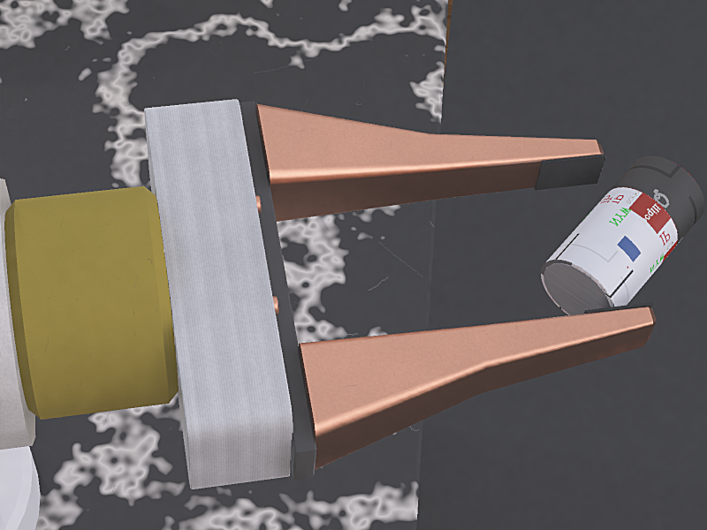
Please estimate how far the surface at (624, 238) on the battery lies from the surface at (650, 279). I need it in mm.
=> It comes to 1556mm.
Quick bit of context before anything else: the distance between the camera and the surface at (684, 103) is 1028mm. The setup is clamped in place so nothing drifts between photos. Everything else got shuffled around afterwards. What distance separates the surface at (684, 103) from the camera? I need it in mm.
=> Depth: 1028mm.
